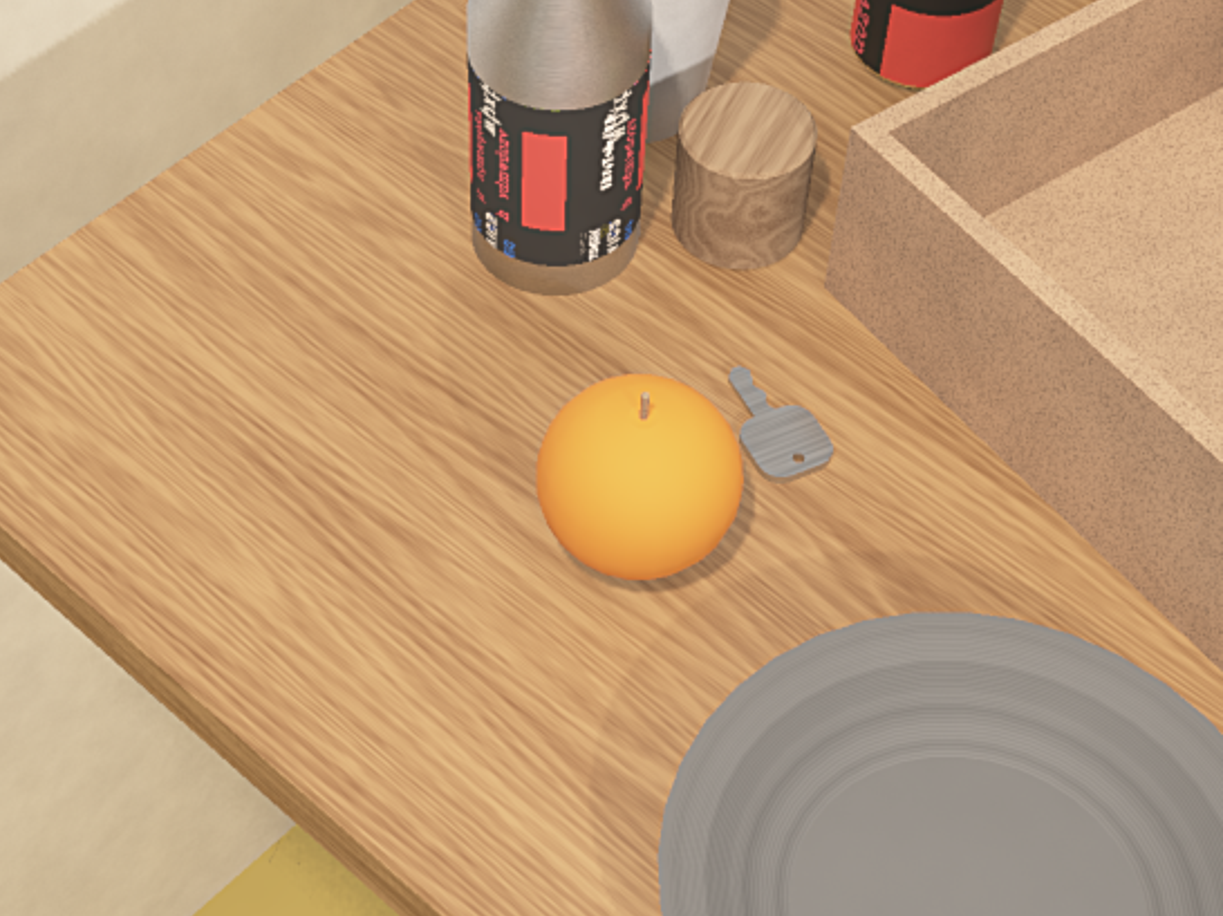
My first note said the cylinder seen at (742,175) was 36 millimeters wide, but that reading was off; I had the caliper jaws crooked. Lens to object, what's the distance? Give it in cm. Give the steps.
Physical span: about 4.5 cm
Edge pixels: (674, 170), (808, 181)
Span in the image = sqrt((808 - 674)^2 + (181 - 170)^2) = 134 px
Focal length: about 2220 px
Depth = focal length * physical span / span in the image = 2220 * 4.5 / 134 = 74.6 cm
